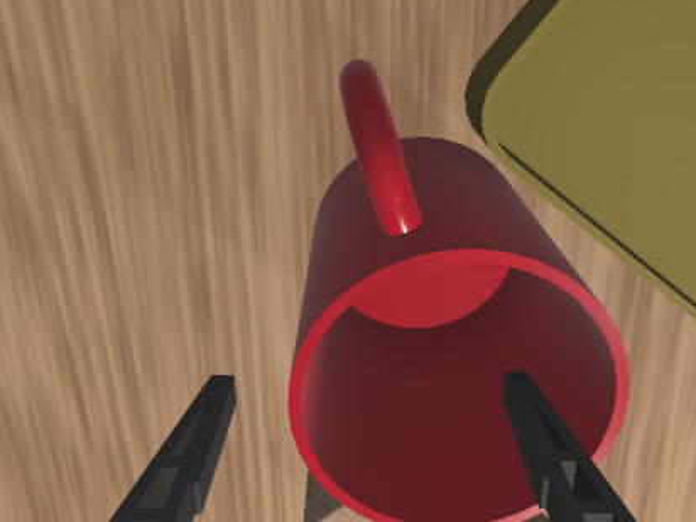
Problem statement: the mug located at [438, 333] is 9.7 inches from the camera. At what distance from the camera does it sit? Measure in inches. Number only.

9.7

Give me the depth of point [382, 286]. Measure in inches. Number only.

9.6

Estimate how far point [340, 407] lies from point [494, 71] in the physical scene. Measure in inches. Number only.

4.3

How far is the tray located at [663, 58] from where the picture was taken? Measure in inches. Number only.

8.2

